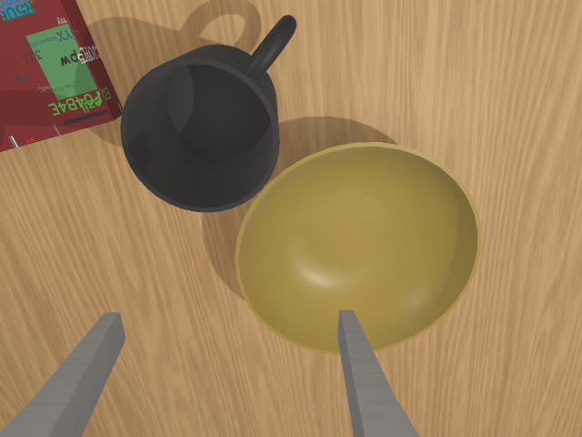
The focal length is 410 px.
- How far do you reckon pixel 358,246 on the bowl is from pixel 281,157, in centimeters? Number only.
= 10.6
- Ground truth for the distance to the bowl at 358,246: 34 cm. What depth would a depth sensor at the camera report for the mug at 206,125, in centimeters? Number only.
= 29.1
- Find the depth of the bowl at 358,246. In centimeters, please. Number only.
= 34
